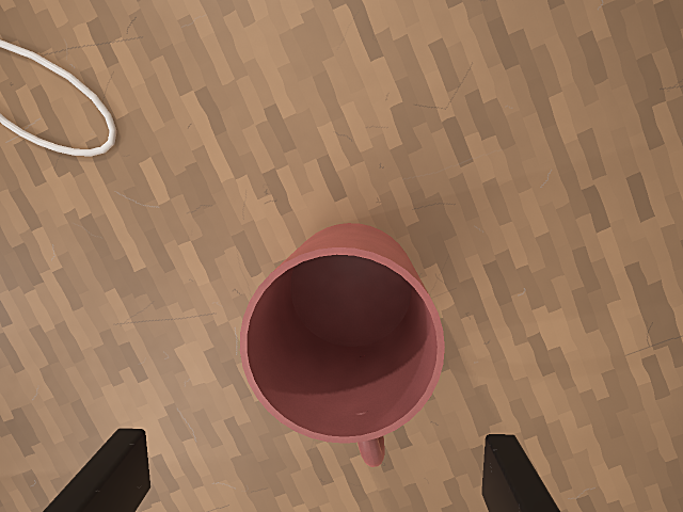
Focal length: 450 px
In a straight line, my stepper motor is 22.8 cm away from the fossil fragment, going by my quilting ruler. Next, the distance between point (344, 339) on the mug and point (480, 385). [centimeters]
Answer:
9.7 cm
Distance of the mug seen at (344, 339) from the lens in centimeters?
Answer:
29.8 cm
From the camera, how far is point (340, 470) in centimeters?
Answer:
31.8 cm
